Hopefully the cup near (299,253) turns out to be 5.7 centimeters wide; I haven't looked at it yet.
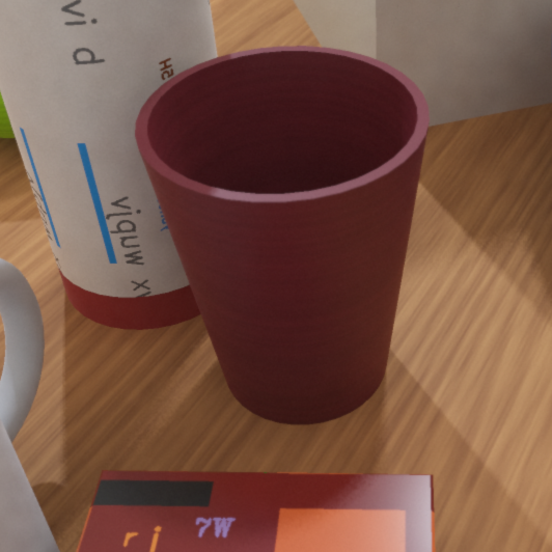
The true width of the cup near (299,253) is 6.6 centimeters.
